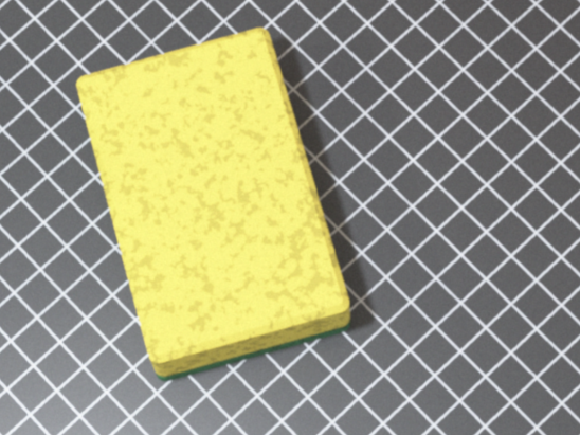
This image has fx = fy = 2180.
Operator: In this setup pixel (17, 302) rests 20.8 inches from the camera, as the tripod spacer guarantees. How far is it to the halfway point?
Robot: 10.4 inches
